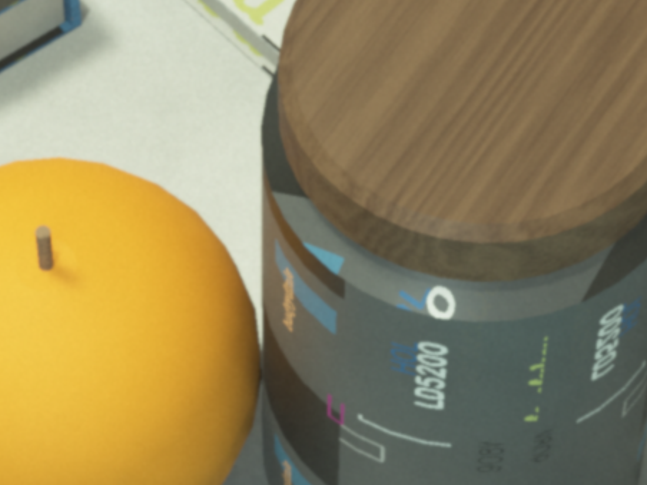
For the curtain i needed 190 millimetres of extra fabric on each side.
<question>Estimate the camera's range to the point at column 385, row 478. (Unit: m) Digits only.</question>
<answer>0.612</answer>
